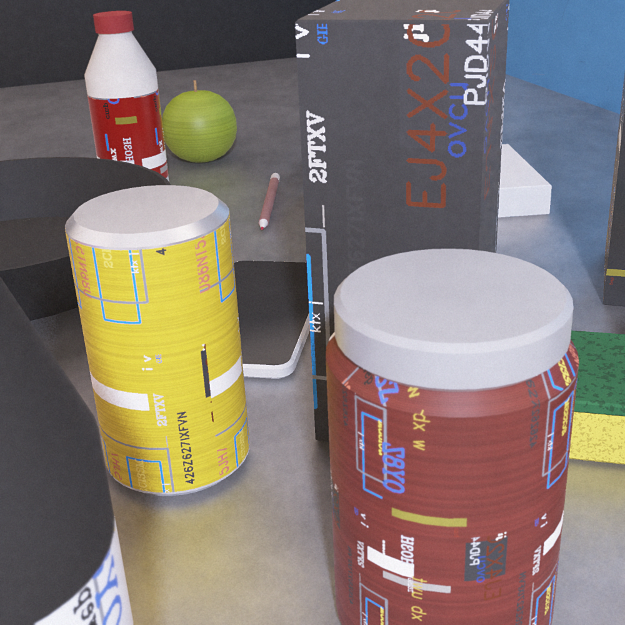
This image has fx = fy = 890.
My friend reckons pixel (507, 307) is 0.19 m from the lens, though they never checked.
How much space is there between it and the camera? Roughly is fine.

0.25 m

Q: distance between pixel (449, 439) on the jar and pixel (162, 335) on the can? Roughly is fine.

0.15 m

